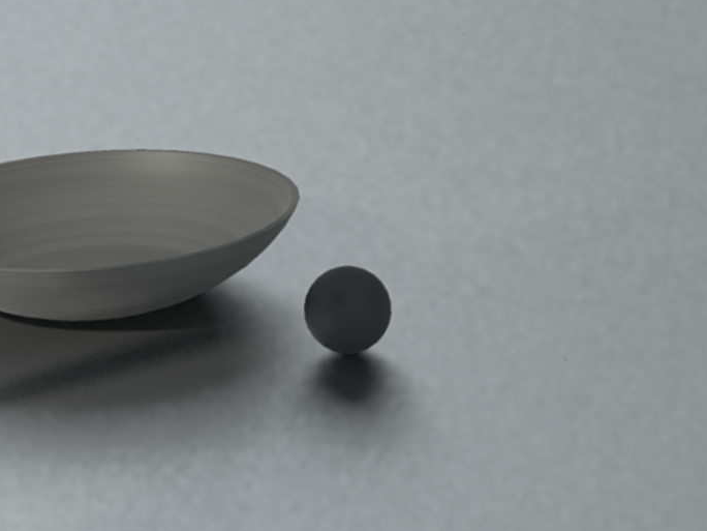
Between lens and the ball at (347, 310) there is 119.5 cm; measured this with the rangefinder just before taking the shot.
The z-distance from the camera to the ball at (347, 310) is 119.5 cm.
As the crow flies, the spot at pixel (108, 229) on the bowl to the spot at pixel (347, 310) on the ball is 19 cm.
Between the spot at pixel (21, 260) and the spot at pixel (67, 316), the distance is 9 cm.
